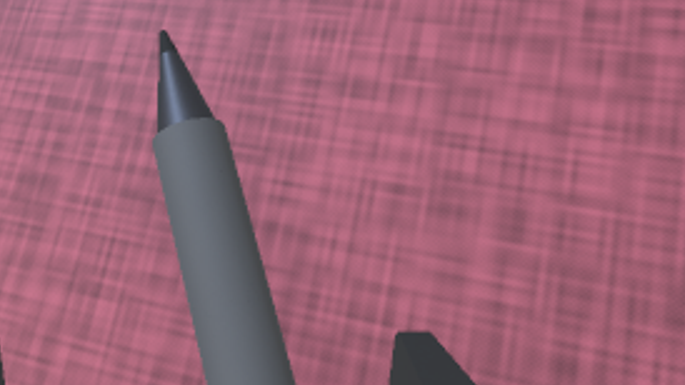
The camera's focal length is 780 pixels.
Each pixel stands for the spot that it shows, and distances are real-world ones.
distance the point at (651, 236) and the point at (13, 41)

My estimate is 14.7 centimeters.

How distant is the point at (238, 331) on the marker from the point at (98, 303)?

Straight line: 3.9 centimeters.

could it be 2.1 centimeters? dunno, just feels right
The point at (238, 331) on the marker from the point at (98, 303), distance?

About 3.9 centimeters.

